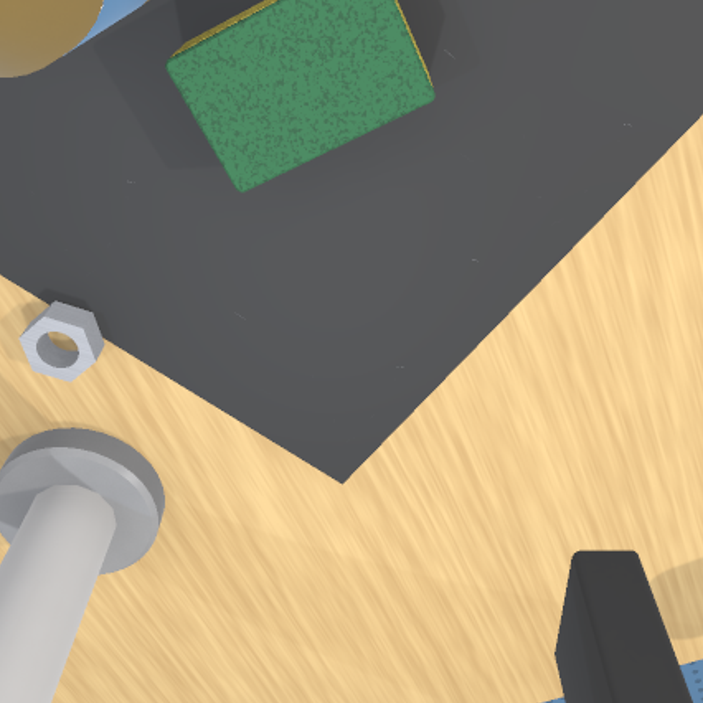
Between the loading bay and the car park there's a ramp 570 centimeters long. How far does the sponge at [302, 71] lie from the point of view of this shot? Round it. 33 centimeters
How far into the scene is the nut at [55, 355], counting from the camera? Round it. 43 centimeters
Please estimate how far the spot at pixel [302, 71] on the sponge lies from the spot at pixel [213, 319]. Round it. 14 centimeters
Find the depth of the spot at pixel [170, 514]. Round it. 49 centimeters
